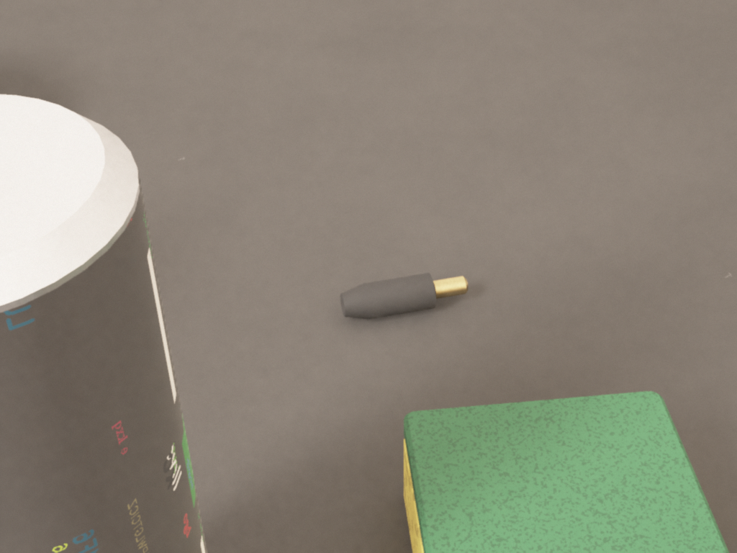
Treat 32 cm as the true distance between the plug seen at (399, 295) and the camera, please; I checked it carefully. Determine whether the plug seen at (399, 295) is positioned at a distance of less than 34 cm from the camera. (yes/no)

yes

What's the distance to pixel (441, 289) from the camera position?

32.5 cm

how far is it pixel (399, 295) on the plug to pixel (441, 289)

1.4 cm

